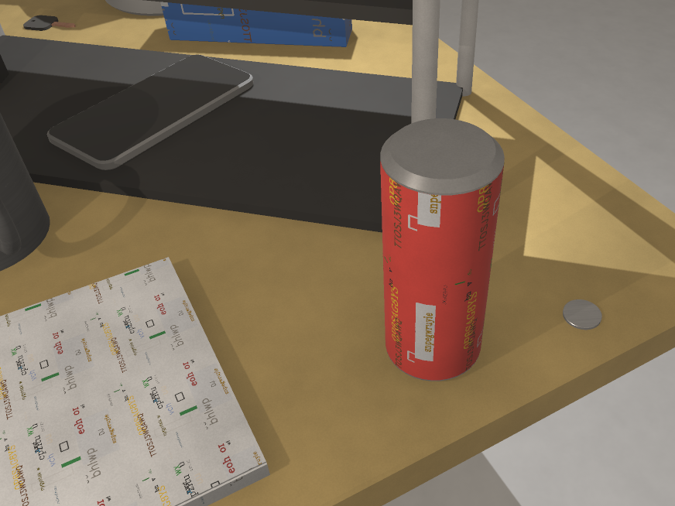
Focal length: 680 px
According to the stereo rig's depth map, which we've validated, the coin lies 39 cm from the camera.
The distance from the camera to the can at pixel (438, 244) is 29 cm.
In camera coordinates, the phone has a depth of 52 cm.
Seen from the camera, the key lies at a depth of 67 cm.
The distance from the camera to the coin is 39 cm.
